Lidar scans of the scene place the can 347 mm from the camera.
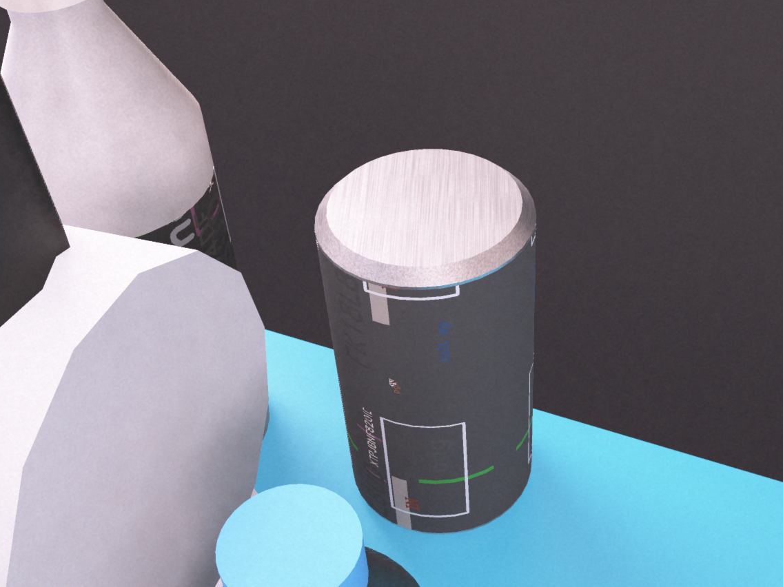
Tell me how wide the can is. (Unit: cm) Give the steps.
Depth = 34.7 cm (as stated)
Edge pixels: (332, 341), (533, 341)
Size in the image = 533 - 332 = 201 px
Focal length ≈ 1040 px
Physical size = depth · size in the image / focal length = 34.7 · 201 / 1040 = 6.7 cm
